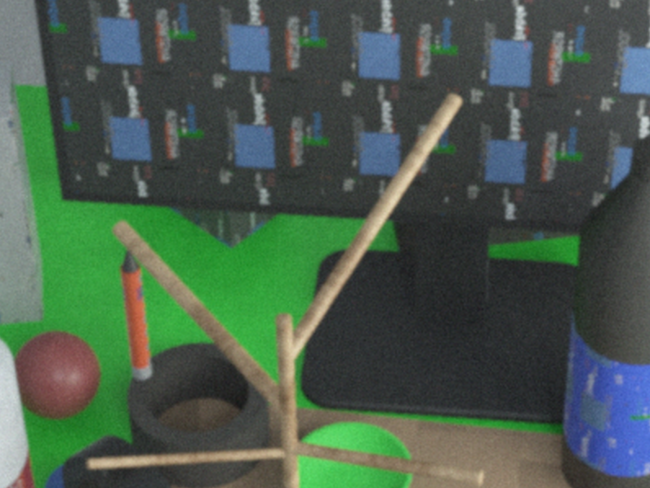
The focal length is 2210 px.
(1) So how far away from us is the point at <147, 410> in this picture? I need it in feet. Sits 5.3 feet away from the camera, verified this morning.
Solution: 5.3 feet.
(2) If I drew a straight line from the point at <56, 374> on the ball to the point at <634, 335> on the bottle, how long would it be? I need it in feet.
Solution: 1.4 feet.
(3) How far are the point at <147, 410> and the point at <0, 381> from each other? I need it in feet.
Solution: 0.8 feet.
